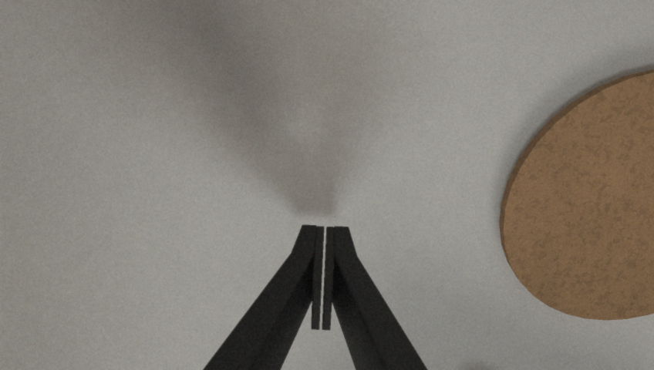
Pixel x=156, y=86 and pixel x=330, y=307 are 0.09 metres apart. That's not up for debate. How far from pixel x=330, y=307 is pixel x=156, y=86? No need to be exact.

Pixel x=156, y=86 and pixel x=330, y=307 are 0.09 metres apart.

